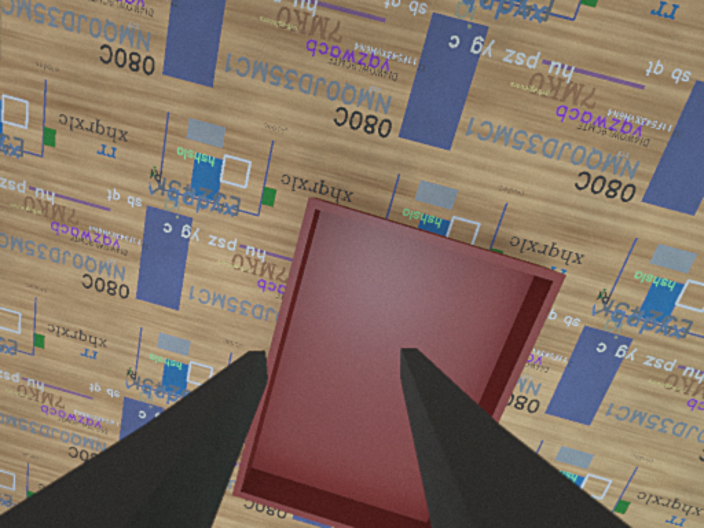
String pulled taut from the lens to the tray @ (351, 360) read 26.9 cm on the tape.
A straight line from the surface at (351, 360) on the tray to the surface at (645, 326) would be 23.2 cm long.
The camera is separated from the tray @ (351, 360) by 26.9 cm.
